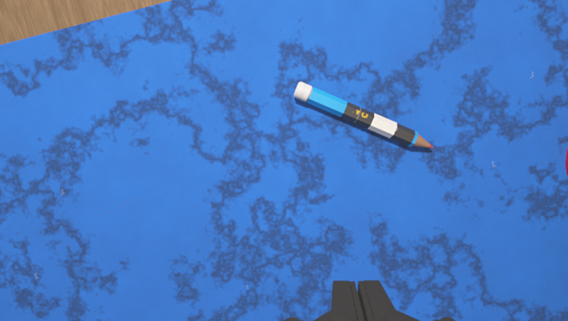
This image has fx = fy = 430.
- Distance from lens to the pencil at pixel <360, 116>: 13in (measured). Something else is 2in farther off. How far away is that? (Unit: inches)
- 15in
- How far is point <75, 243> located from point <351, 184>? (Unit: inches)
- 9in
